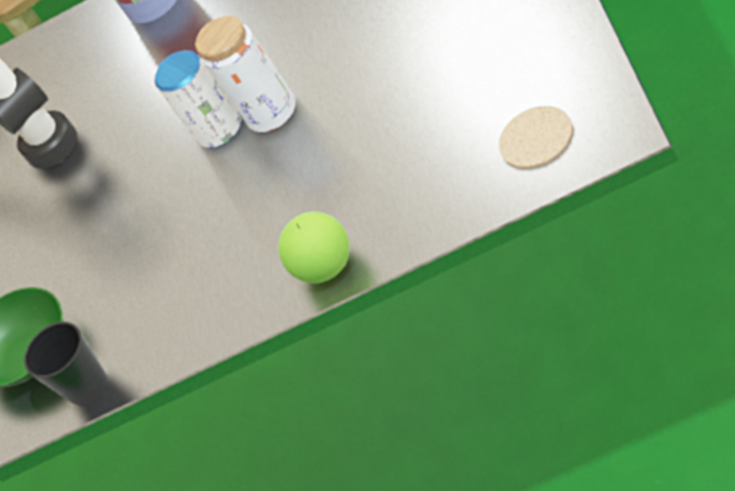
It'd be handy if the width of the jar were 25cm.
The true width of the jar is 7cm.
